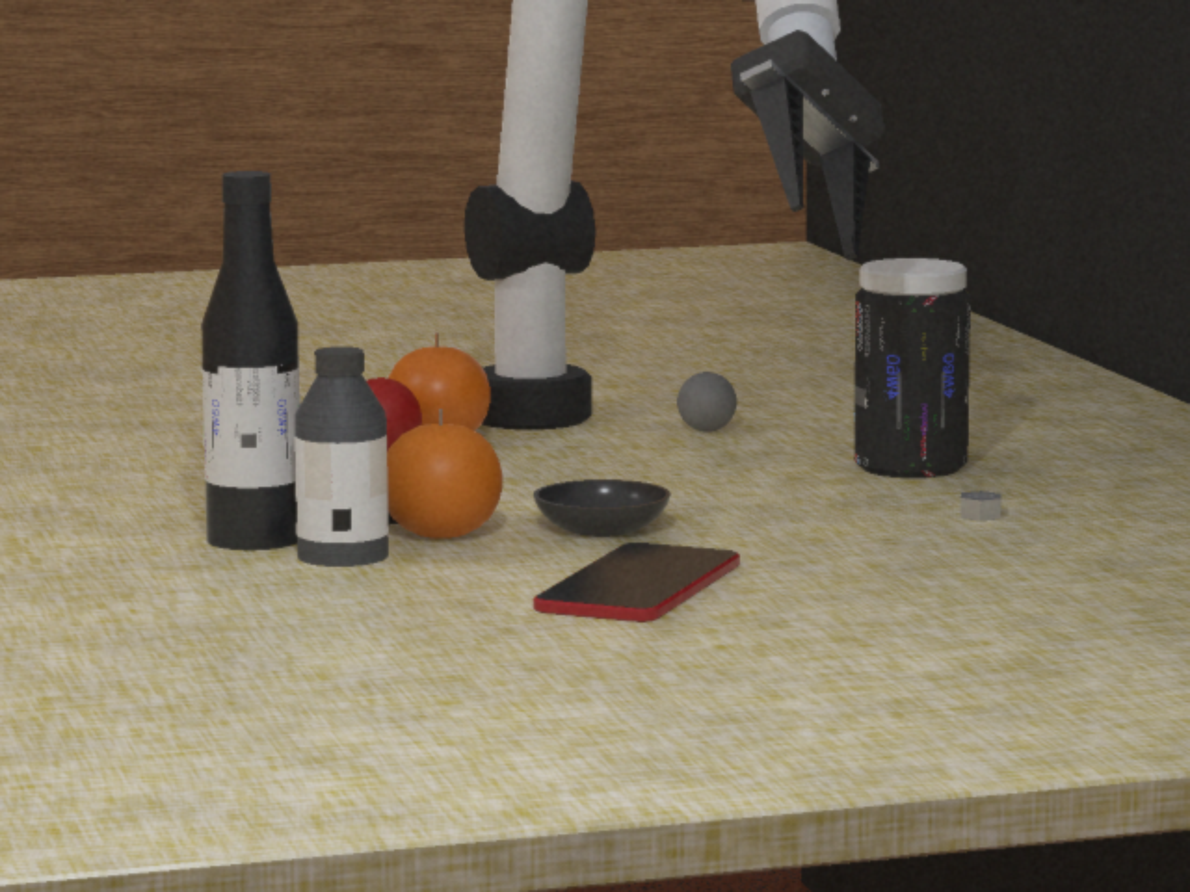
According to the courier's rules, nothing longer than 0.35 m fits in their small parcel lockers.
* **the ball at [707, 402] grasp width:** 0.04 m
